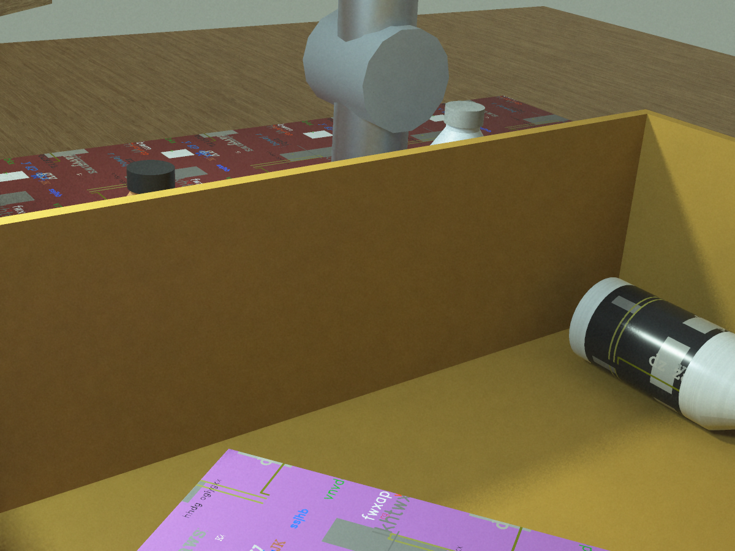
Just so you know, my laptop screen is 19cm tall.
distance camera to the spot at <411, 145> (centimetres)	125
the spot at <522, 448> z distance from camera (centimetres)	67
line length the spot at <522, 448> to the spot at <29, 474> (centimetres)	30
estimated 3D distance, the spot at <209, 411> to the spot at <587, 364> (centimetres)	29
